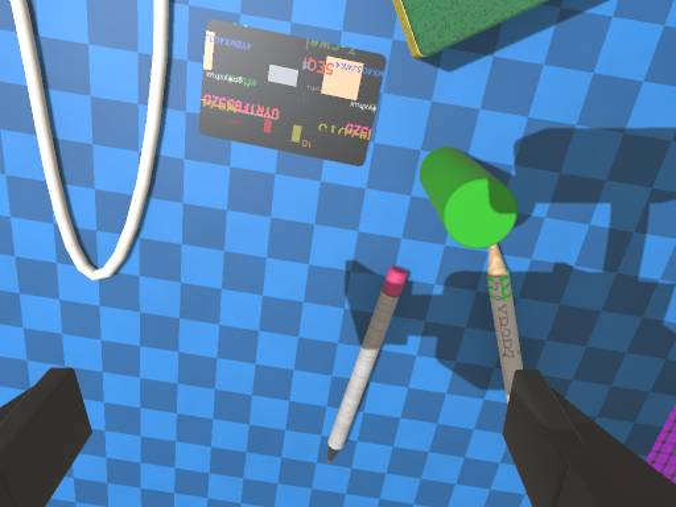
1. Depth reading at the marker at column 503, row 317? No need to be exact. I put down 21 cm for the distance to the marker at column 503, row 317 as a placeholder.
Approximately 25 cm
